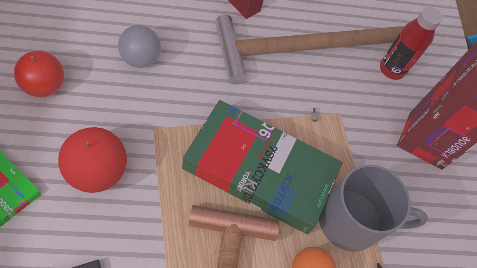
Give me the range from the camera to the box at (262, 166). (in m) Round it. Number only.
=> 0.6
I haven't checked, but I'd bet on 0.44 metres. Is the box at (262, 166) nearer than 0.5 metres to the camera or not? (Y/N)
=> N
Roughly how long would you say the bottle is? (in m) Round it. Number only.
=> 0.13
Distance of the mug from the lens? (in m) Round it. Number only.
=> 0.63
